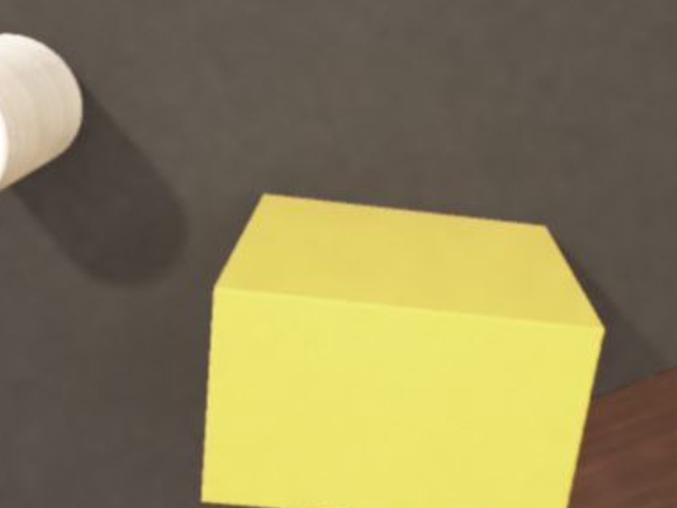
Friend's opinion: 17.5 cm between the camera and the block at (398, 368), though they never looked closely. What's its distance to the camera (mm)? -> around 214 mm
